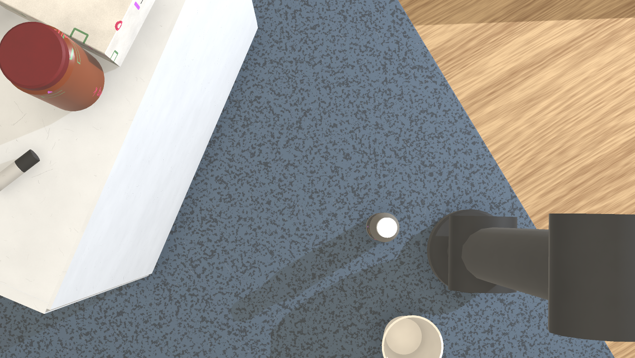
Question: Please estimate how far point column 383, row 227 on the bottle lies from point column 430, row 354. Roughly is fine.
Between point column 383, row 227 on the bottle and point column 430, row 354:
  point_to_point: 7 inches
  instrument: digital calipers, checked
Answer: 7 inches

